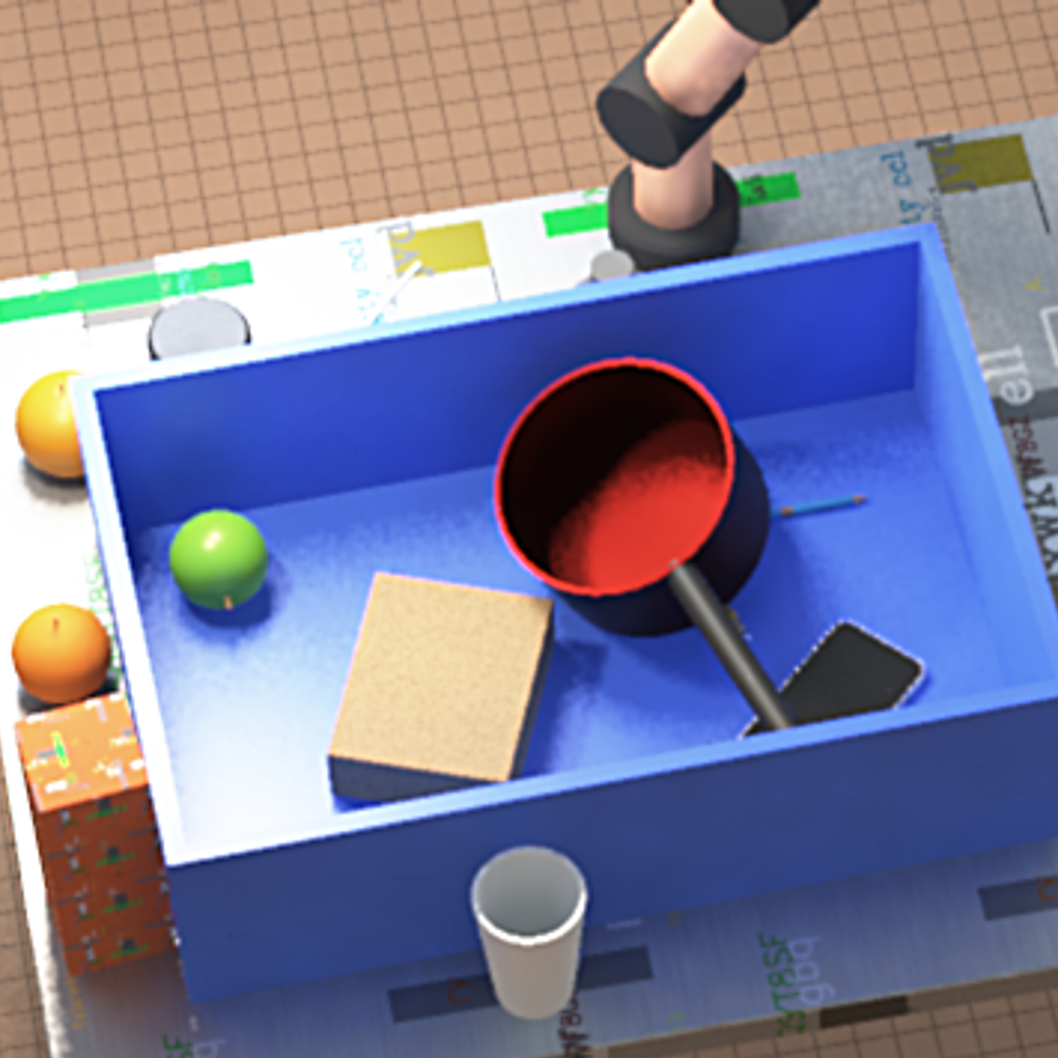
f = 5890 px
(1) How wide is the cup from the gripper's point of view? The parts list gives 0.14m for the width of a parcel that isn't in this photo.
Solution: 0.06m.
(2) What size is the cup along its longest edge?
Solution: 0.12m.
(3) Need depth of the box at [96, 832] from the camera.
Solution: 3.78m.
